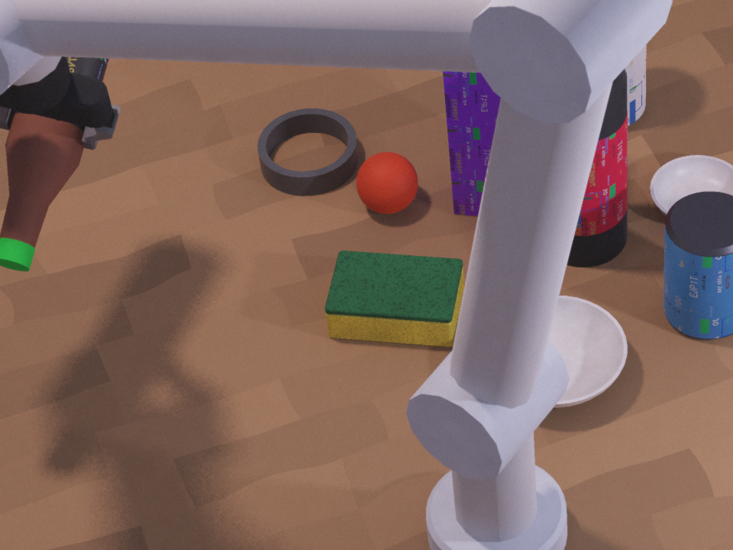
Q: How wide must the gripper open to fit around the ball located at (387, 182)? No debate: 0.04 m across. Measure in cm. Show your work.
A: Physical size ≈ 4.0 cm (from the question)
There's nothing to calculate: the width is 4.0 cm.
